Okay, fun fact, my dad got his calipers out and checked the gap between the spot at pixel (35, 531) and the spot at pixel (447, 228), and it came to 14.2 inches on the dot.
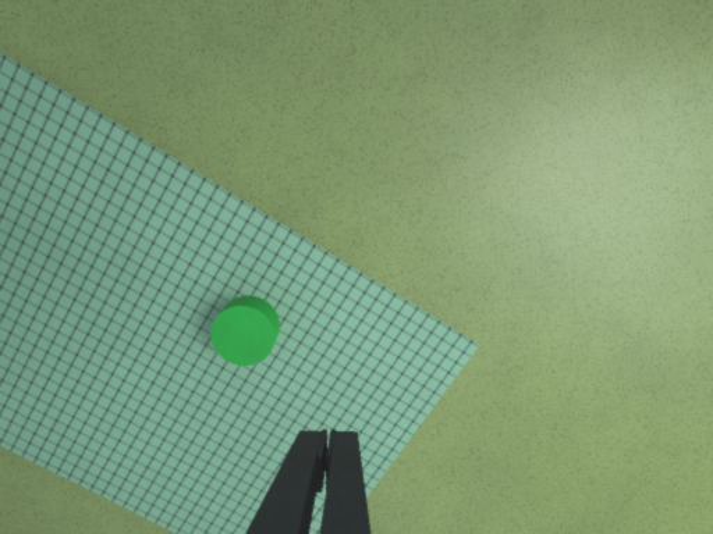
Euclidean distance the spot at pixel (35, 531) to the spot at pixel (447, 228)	14.2 inches
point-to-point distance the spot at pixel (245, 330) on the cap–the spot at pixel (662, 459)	11.7 inches
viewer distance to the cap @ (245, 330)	11.6 inches
